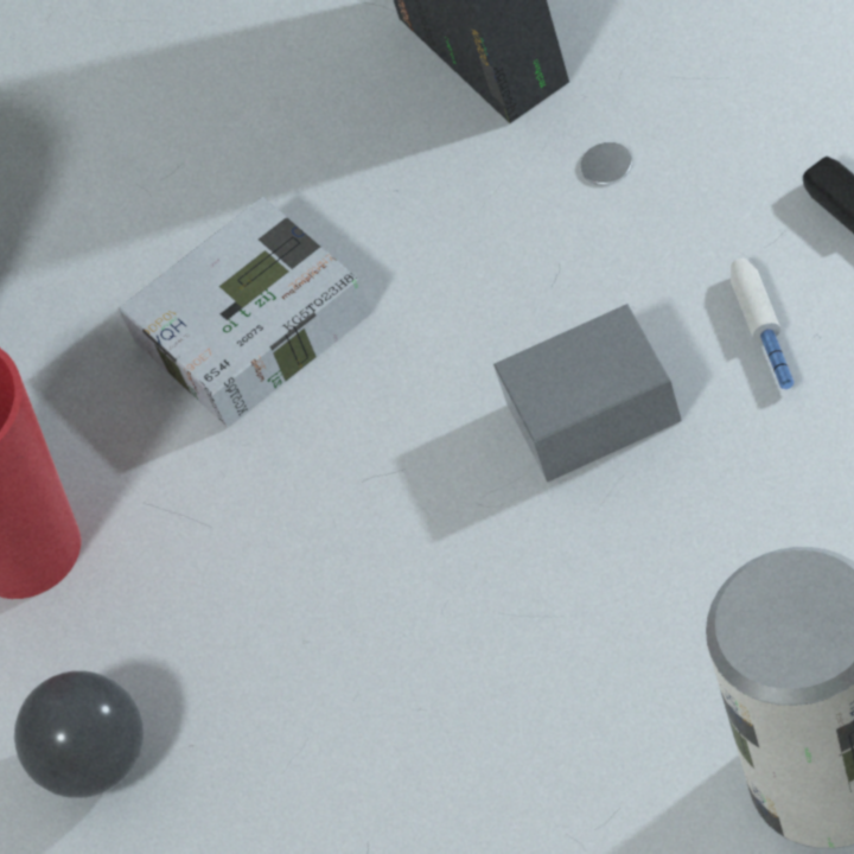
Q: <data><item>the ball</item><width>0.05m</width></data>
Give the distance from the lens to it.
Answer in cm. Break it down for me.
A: Physical span = 5.0 cm (your figure)
Opposite edges: (14, 734), (142, 734)
Span in pixels = 142 − 14 = 128 px
Focal length ≈ 3280 px
Depth = focal length × physical span / span in pixels = 3280 × 5.0 / 128 = 128.1 cm
